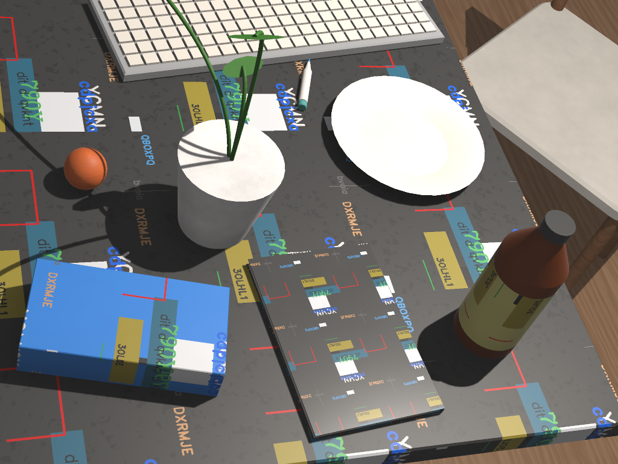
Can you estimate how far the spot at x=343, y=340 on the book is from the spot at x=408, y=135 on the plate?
0.317 m.

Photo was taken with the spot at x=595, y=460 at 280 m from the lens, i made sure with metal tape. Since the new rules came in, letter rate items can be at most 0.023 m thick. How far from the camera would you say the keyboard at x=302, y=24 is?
1.291 m.

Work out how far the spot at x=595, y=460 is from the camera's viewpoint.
Roughly 2.059 m. The 280 m figure must have the wrong number or unit.

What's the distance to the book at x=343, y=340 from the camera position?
1.018 m.

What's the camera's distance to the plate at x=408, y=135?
1.231 m.

